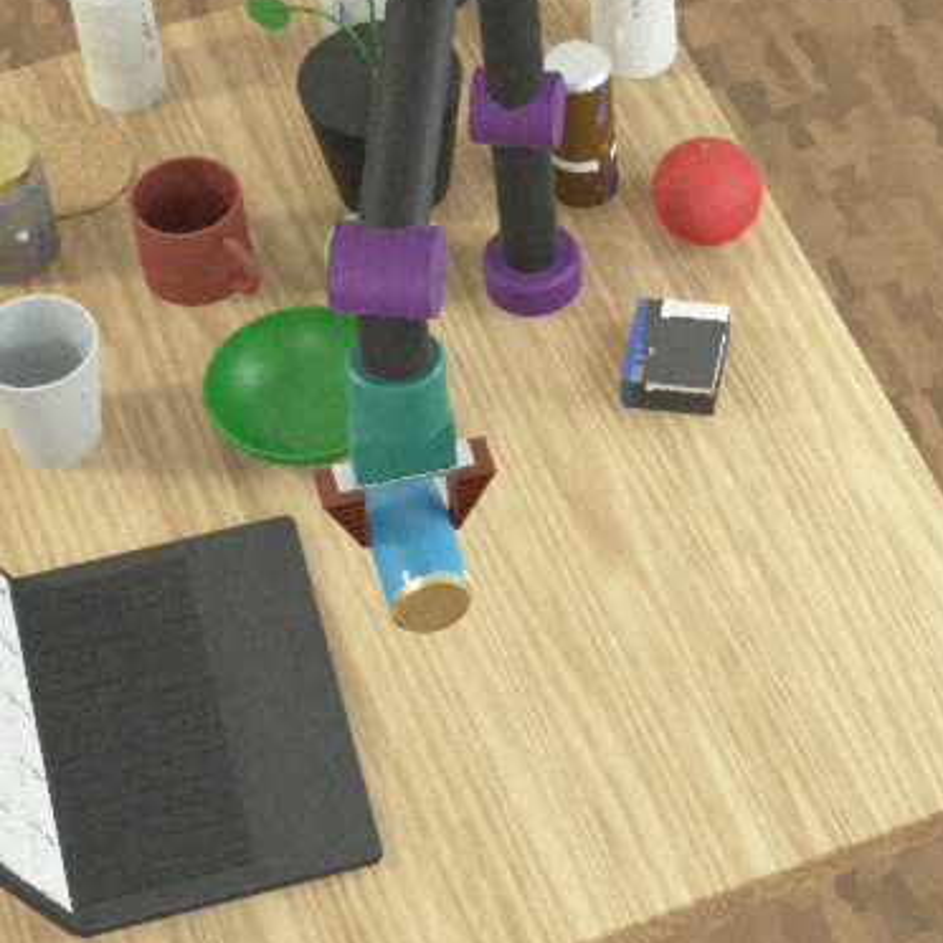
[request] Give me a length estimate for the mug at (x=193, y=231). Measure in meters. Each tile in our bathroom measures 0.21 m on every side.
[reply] 0.11
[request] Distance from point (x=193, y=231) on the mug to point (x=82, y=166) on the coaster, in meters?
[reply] 0.12
